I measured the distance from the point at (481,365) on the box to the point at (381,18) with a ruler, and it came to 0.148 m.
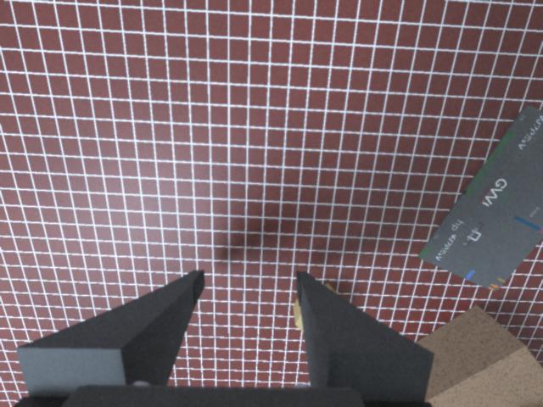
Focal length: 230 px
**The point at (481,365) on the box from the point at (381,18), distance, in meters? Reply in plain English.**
In the real scene, the point at (481,365) on the box and the point at (381,18) are separated by 0.148 m, point to point.

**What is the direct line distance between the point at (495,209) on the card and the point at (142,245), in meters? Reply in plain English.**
The distance from the point at (495,209) on the card to the point at (142,245) is 0.163 m.

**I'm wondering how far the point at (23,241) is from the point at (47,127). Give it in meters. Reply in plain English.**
From the point at (47,127) to the point at (23,241) it is 0.057 m.

